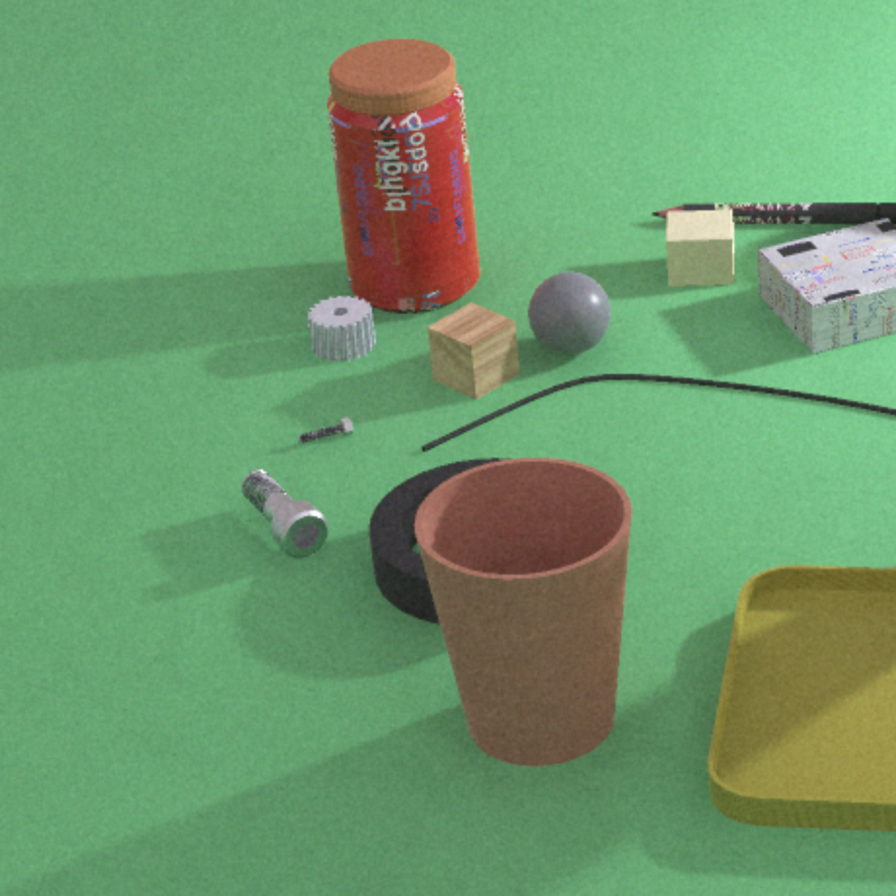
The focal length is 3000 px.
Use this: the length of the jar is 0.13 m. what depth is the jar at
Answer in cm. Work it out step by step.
Actual size = 13.0 cm (as stated)
Edges: (388, 39), (418, 312)
Size in pixels = √((418 − 388)² + (312 − 39)²) = 275 px
Distance from the camera = focal length × actual size ÷ size in pixels = 3000 × 13.0 ÷ 275 = 141.8 cm
